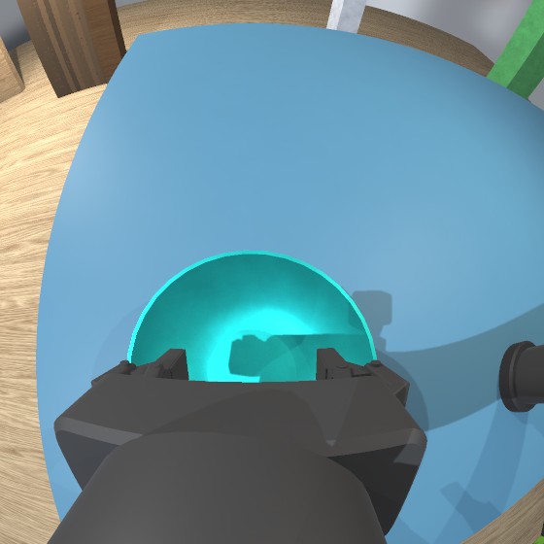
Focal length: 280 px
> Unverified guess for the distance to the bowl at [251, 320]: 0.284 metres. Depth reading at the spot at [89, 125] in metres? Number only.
0.313
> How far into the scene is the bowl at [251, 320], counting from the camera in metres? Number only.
0.232
